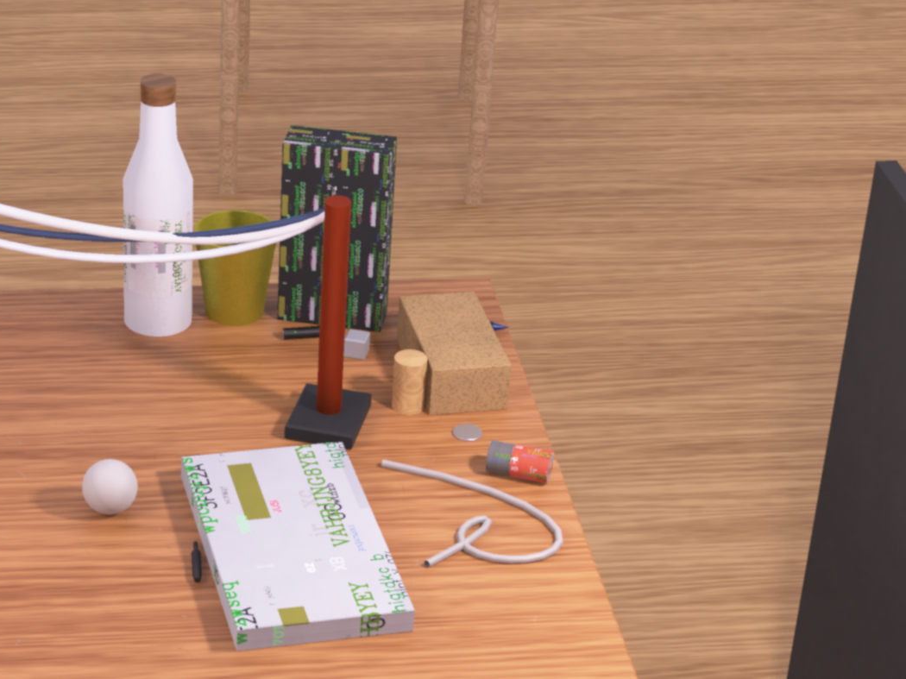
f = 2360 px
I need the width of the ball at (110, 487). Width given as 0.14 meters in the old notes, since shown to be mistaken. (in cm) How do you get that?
Depth: about 181.6 cm
Opposite edges: (82, 486), (136, 486)
Size in pixels = 136 - 82 = 54 px
Real size = depth * size in pixels / focal length = 181.6 * 54 / 2360 = 4.2 cm
